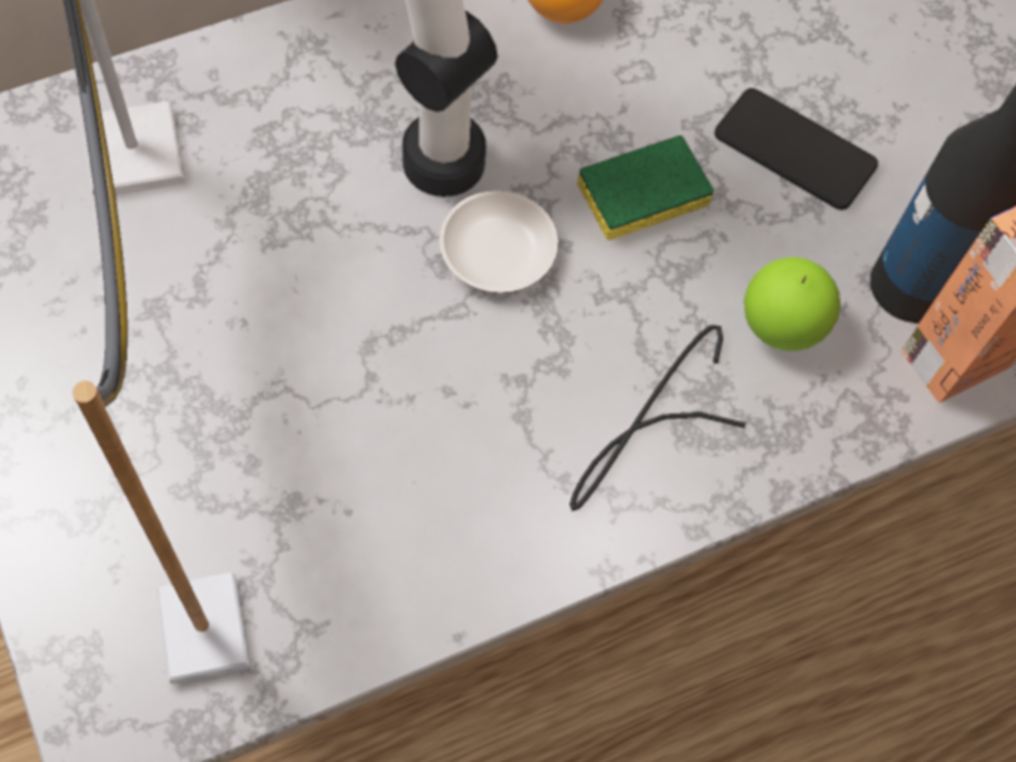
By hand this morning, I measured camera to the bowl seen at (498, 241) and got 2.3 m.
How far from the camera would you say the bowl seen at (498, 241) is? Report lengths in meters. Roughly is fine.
2.3 m.

